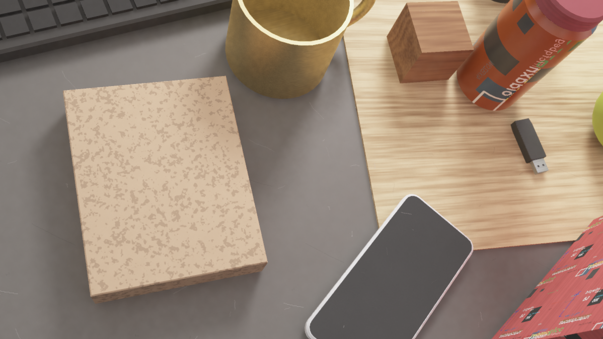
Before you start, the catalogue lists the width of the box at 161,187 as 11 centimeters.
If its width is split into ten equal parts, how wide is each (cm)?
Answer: 1.1 centimetres
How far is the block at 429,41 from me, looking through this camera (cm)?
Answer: 45.2 centimetres
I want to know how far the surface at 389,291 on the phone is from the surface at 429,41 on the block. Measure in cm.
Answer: 19.4 centimetres
